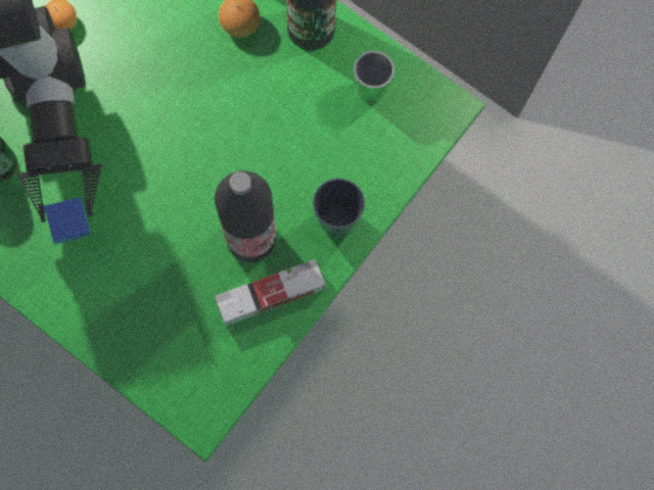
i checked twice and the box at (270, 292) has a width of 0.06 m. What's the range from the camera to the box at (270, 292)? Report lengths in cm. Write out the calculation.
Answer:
Physical span = 6.0 cm (your figure)
Edges: (265, 278), (276, 307)
Span in the image = √((276 - 265)² + (307 - 278)²) = 31 px
Focal length ≈ 990 px
Depth = focal length × physical span / span in the image = 990 × 6.0 / 31 = 191.6 cm
